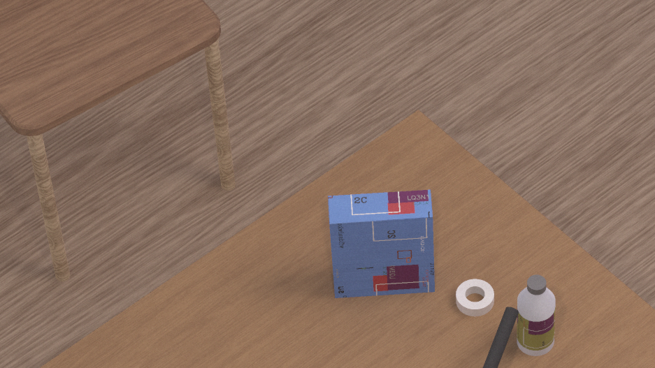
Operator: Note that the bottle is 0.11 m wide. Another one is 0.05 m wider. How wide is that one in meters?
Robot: 0.16
